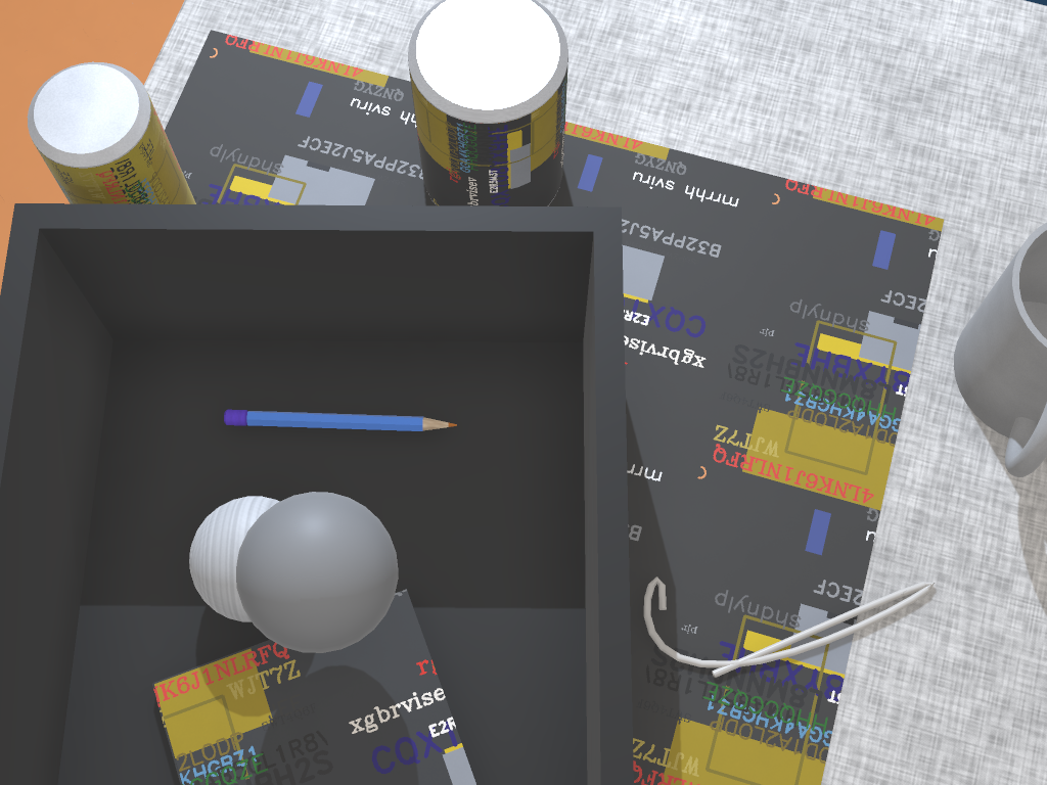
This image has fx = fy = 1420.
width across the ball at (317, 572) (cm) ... 6.5
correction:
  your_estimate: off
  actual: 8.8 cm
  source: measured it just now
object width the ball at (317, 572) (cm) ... 8.8
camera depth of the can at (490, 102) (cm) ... 86.4
